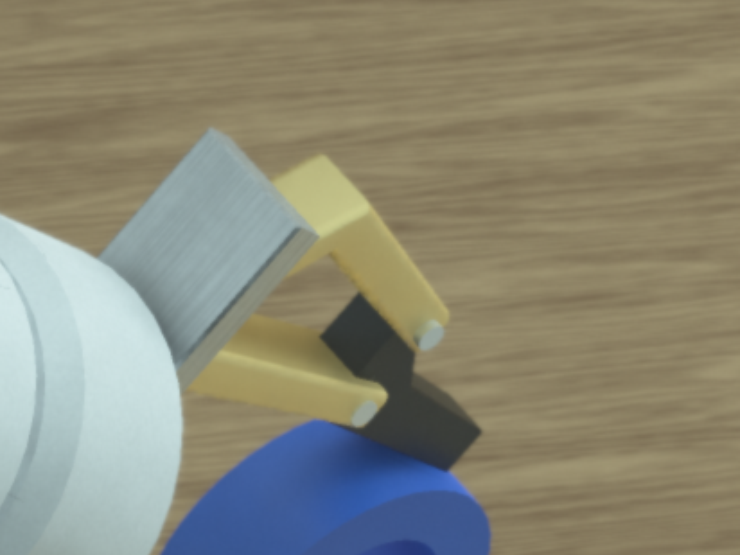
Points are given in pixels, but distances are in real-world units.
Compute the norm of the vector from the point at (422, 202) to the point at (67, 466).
The distance is about 148.6 centimeters.
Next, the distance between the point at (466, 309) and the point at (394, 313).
~138.6 centimeters
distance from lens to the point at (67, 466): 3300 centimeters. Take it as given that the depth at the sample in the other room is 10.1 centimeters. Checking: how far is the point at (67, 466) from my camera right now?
3300 centimeters can't be right. It looks like about 71.9 centimeters.
